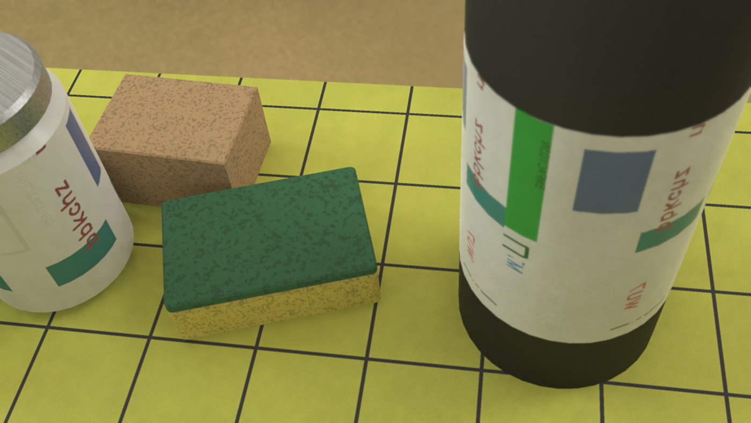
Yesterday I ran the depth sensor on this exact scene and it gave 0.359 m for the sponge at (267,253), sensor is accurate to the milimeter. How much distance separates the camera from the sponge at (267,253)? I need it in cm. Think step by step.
Depth = 35.9 cm (as stated)
There's nothing to calculate: the depth is 35.9 cm.
